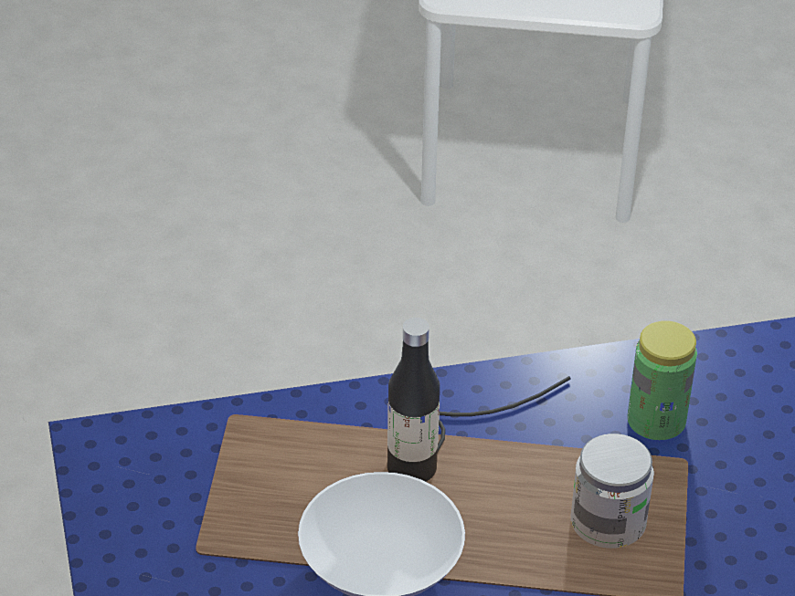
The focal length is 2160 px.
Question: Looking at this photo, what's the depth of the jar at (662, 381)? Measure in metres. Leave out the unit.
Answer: 2.57

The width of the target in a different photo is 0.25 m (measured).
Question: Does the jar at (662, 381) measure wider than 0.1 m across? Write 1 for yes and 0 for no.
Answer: 0

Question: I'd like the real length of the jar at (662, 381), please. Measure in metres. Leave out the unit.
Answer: 0.15

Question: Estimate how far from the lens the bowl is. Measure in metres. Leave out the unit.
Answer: 2.51

